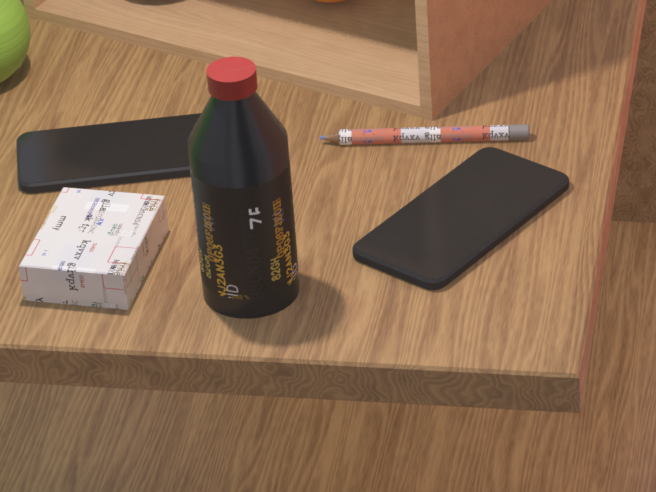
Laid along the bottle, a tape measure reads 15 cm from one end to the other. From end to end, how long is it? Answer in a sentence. Along its longest axis, the bottle measures 15 cm.
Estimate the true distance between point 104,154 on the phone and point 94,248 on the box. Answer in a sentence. In the real scene, point 104,154 on the phone and point 94,248 on the box are separated by 13 cm, point to point.
